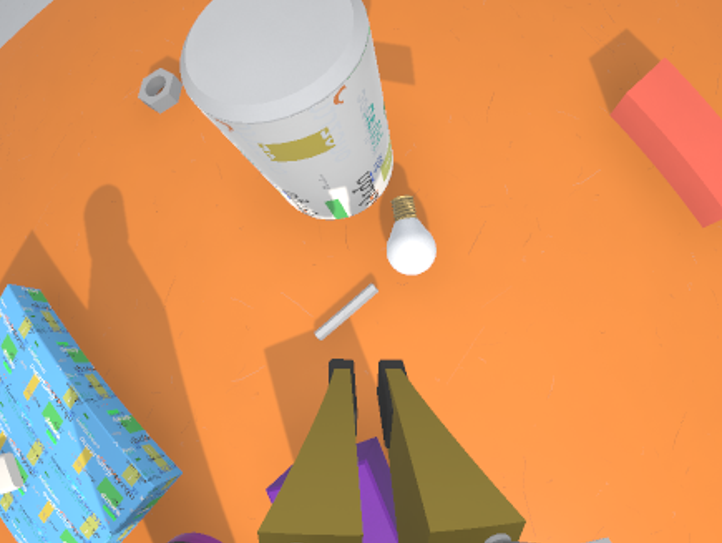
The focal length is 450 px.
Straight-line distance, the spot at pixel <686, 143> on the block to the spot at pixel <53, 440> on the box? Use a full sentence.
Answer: The Euclidean distance from the spot at pixel <686, 143> on the block to the spot at pixel <53, 440> on the box measures 40 centimetres.
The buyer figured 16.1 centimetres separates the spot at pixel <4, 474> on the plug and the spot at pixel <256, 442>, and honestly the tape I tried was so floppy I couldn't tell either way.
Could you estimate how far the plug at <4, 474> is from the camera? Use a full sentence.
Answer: The plug at <4, 474> has a depth from the camera of 20.1 centimetres.
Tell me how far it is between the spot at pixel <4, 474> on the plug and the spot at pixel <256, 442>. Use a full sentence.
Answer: The segment joining the spot at pixel <4, 474> on the plug and the spot at pixel <256, 442> has a length of 17.6 centimetres.
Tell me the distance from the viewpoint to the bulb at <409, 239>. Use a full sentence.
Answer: The range from the camera to the bulb at <409, 239> is 20.9 centimetres.
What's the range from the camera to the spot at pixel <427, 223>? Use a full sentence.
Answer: The spot at pixel <427, 223> sits 23.4 centimetres from the camera.
